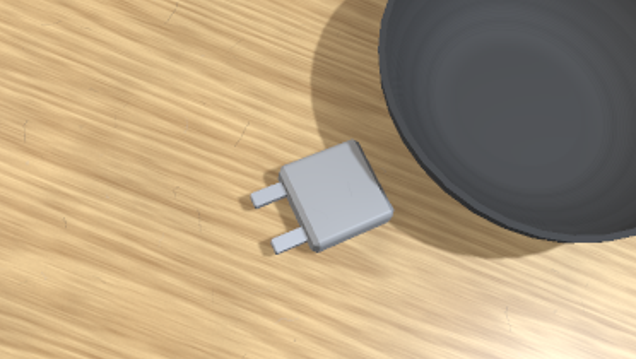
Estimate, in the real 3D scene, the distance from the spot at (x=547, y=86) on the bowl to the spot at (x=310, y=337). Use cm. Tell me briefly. approx 17 cm
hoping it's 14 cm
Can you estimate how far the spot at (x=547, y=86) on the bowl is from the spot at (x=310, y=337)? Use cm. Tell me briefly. Straight line: 17 cm.
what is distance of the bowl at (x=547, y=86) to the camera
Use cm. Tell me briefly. 33 cm from the camera.
